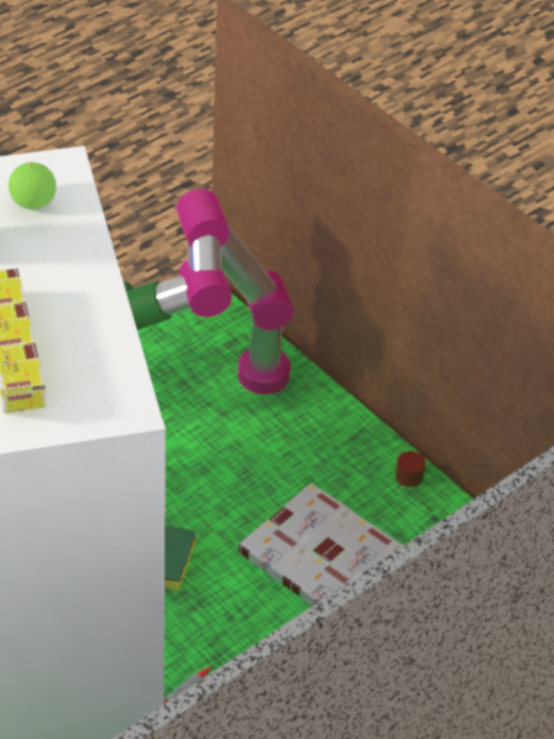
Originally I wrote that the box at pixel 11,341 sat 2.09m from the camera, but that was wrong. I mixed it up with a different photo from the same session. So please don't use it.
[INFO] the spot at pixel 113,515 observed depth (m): 2.25
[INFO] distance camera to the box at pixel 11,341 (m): 2.2
